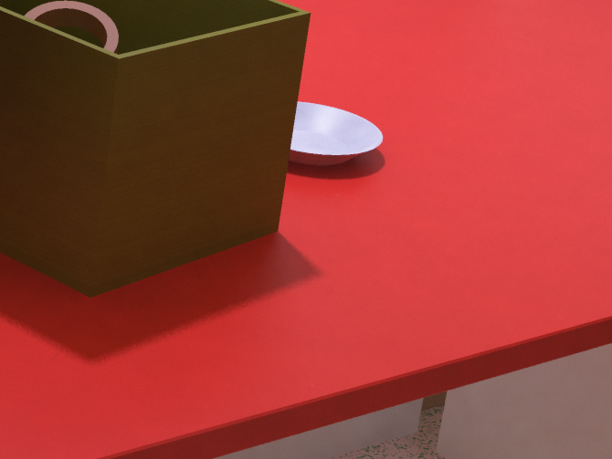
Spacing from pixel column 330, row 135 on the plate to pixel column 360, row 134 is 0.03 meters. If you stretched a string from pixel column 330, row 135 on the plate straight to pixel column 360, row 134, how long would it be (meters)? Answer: 0.03 meters
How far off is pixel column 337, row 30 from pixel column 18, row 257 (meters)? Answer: 0.76 meters
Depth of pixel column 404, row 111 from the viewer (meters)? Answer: 2.12 meters
